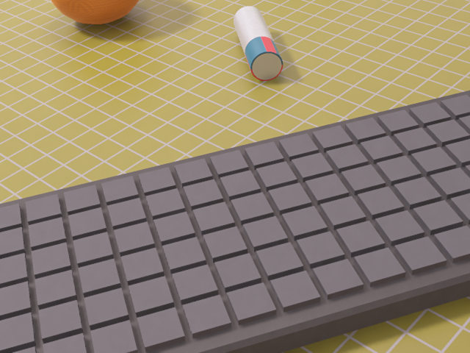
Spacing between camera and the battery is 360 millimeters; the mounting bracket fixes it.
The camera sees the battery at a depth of 360 millimeters.
